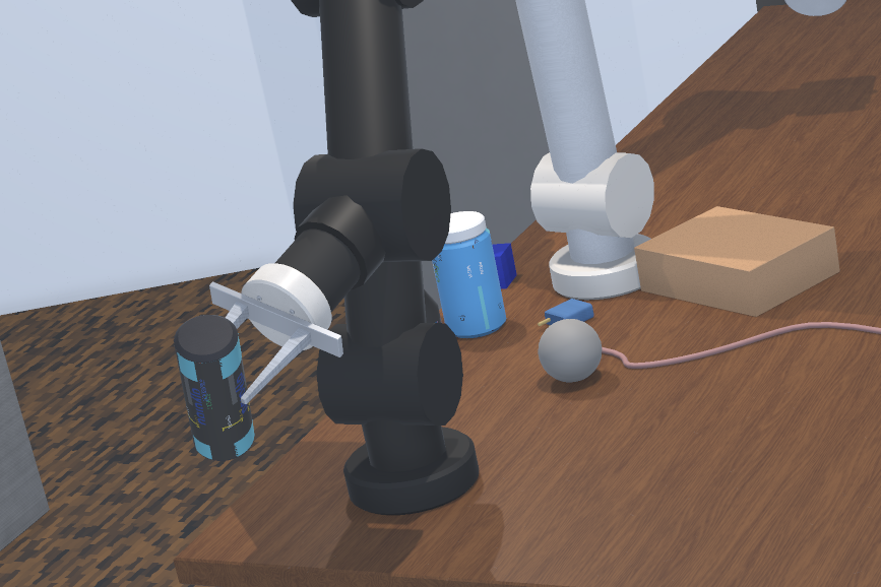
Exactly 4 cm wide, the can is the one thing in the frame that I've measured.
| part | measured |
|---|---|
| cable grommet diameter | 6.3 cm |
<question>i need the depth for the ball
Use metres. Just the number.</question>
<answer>1.77</answer>
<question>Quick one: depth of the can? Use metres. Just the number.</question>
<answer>1.4</answer>
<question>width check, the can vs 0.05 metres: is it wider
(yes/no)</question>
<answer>no</answer>
